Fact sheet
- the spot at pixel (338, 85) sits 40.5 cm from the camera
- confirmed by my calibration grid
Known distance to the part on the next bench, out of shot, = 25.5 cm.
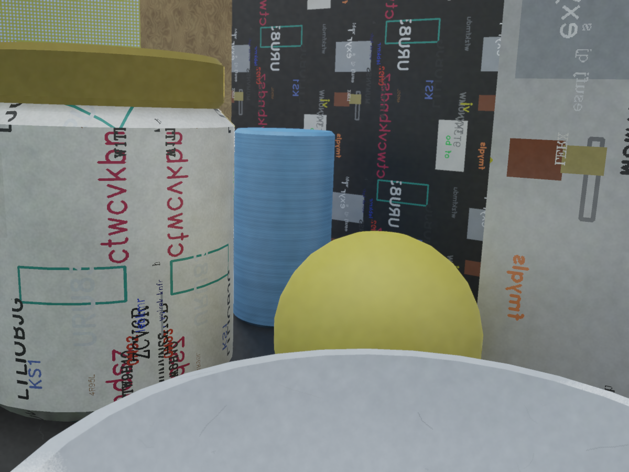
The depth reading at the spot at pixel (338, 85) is 40.5 cm.
